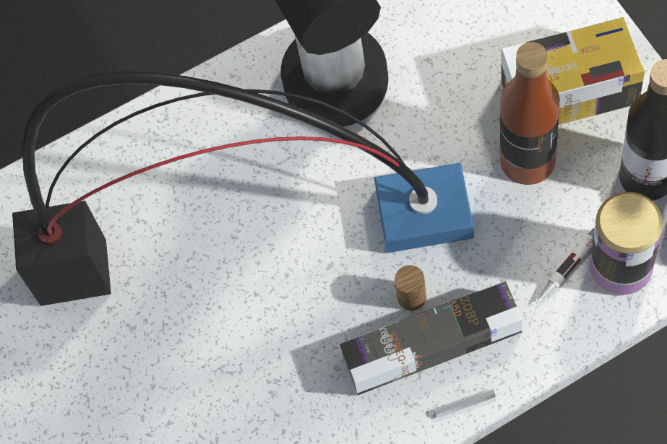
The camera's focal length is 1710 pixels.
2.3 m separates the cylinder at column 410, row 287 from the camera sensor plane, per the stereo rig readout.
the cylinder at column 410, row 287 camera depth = 2.3 m.
